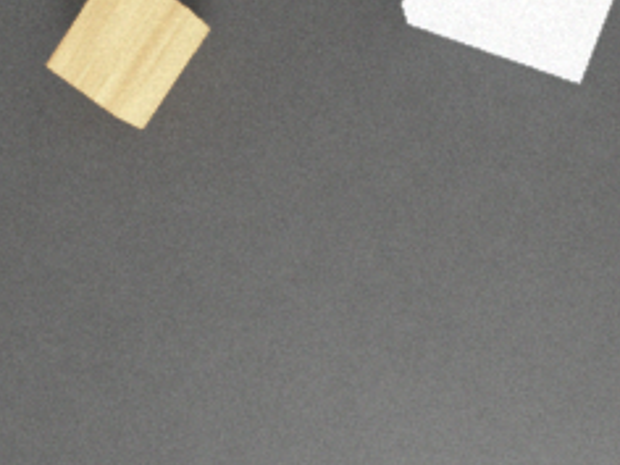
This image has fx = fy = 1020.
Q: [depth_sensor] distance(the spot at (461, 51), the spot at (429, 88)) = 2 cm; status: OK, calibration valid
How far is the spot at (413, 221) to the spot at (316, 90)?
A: Roughly 7 cm
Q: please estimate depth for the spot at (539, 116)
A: Roughly 42.6 cm
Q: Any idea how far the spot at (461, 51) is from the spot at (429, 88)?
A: 2 cm
